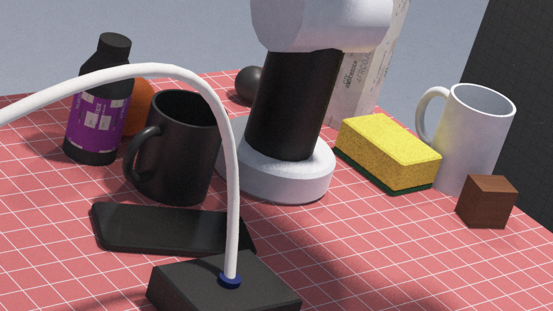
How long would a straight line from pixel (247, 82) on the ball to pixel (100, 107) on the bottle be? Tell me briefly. I'd say 0.8 feet.
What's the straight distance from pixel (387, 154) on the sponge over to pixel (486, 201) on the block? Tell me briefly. That's roughly 0.4 feet.
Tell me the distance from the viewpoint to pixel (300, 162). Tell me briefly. The camera is 4.5 feet from pixel (300, 162).
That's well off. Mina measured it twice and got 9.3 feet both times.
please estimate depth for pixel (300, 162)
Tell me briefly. 9.3 feet, going by the figure you gave.
